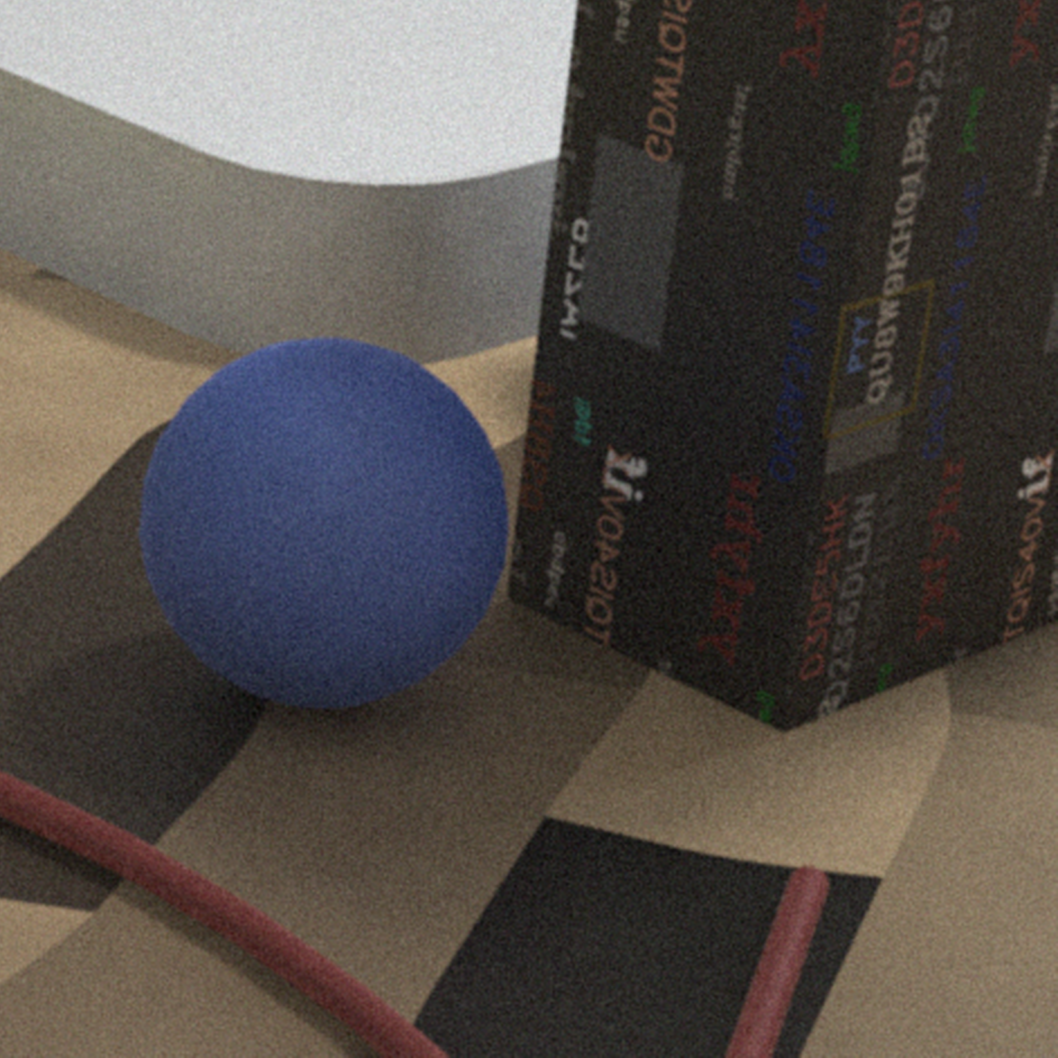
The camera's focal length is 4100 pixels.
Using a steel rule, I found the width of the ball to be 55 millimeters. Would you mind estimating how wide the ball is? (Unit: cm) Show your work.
Physical size = 5.5 cm (as stated)
Answer: 5.5 cm
